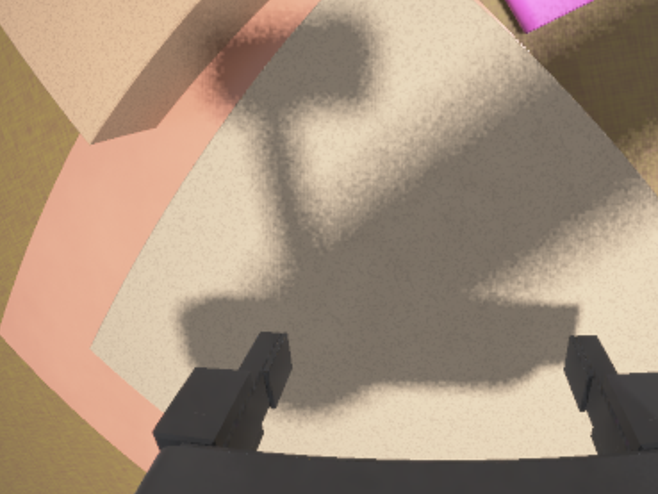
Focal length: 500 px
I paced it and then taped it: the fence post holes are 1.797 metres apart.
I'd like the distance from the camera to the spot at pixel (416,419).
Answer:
~0.218 metres
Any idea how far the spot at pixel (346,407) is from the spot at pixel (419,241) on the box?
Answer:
~0.089 metres
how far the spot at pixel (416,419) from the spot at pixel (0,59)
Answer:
~0.317 metres
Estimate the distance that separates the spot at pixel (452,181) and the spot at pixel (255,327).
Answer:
~0.107 metres
